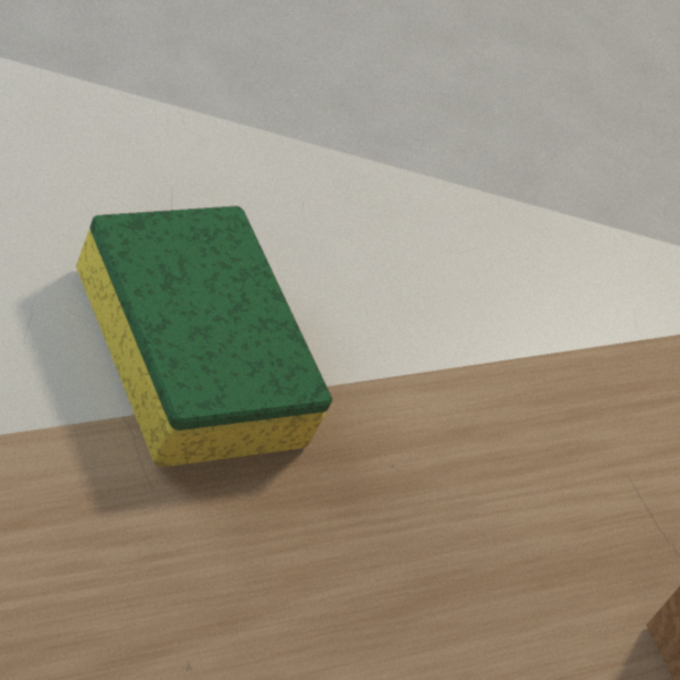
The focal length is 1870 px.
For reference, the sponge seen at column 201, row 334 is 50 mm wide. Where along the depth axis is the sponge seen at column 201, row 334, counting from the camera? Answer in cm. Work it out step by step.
Physical size = 5.0 cm (given)
Edges: (116, 365), (285, 297)
Size in the image = sqrt((285 - 116)**2 + (365 - 297)**2) = 182 px
Distance from the camera = focal length * physical size / size in the image = 1870 * 5.0 / 182 = 51.4 cm
